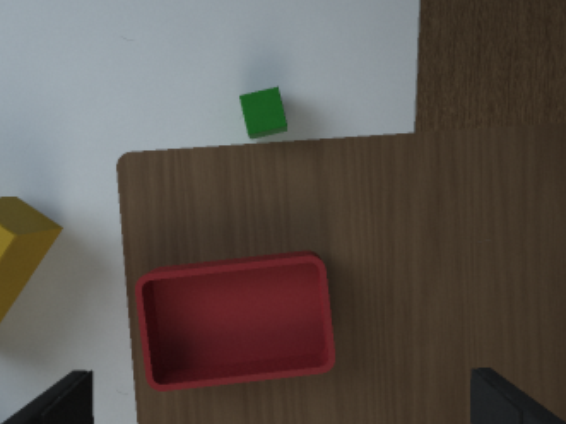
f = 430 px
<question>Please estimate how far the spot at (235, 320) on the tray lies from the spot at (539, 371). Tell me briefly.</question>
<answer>About 295 millimetres apart.</answer>
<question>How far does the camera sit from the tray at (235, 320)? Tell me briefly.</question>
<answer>The depth is 405 millimetres.</answer>
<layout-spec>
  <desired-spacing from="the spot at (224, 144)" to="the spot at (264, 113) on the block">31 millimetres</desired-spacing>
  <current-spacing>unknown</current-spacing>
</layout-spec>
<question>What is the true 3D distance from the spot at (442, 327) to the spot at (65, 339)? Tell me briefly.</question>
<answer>I get 358 millimetres.</answer>
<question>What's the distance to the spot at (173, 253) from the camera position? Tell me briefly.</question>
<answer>Its depth is about 405 millimetres.</answer>
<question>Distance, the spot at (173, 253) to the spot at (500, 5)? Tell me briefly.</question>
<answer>roughly 1280 millimetres</answer>
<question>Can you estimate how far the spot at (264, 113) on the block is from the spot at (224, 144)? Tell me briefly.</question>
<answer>Around 55 millimetres.</answer>
